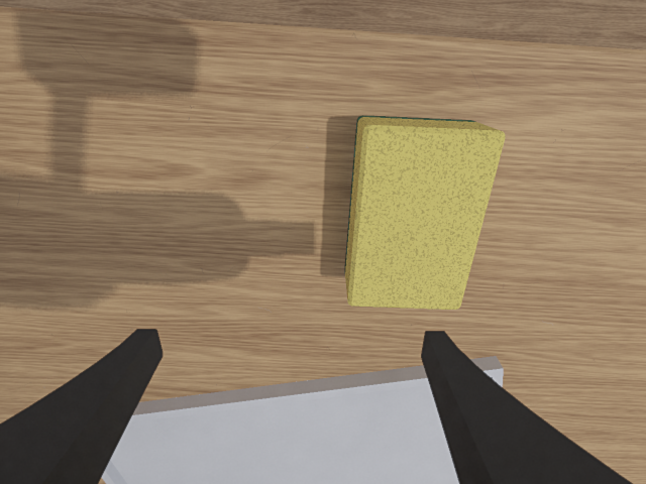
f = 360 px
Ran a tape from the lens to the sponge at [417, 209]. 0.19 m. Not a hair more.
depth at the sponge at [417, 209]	0.19 m
